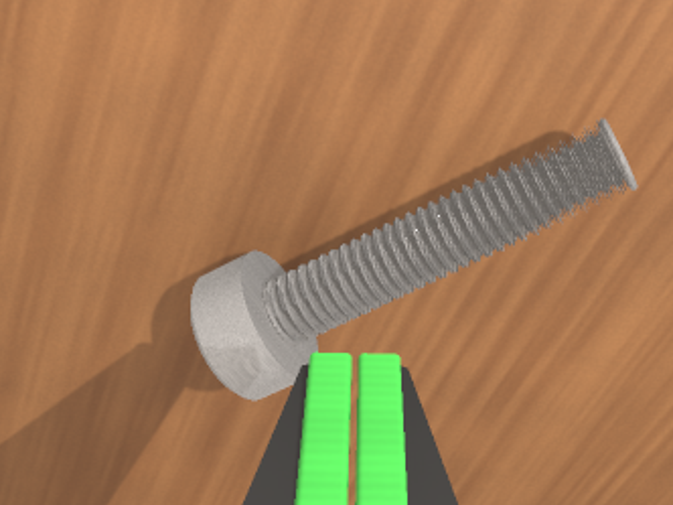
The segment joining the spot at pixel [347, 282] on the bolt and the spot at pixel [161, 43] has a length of 6 centimeters.
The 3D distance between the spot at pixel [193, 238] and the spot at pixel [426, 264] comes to 5.7 centimeters.
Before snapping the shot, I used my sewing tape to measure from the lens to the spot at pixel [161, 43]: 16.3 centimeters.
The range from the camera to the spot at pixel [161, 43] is 16.3 centimeters.
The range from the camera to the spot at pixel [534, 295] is 19.2 centimeters.
